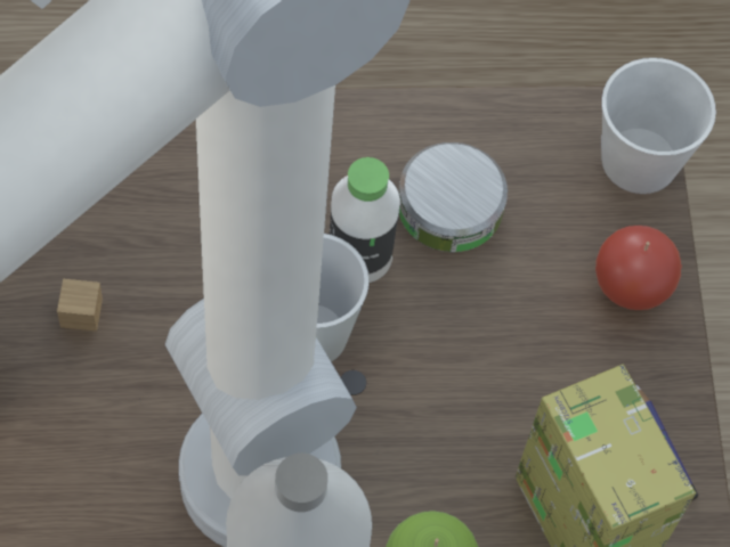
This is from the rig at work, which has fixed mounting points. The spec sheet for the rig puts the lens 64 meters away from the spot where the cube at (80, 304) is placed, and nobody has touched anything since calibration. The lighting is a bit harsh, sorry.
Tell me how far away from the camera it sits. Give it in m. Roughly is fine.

It looks closer to 1.42 meters, so I'd double-check that 64 meters.

